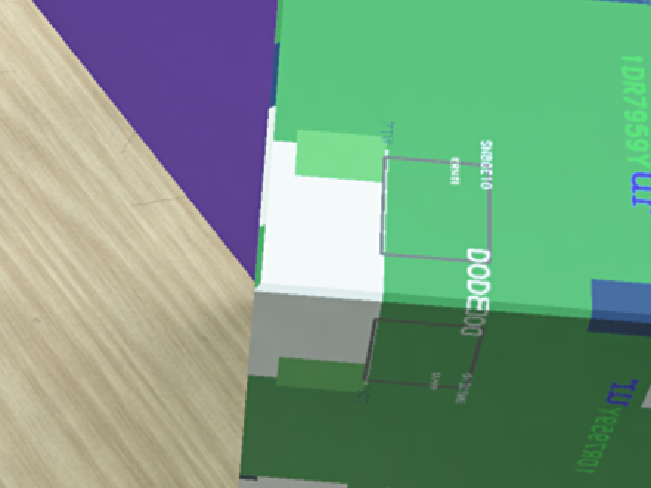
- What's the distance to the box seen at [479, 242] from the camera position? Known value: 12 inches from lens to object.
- 12 inches
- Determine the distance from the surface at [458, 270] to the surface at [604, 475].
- Approximately 2.5 inches
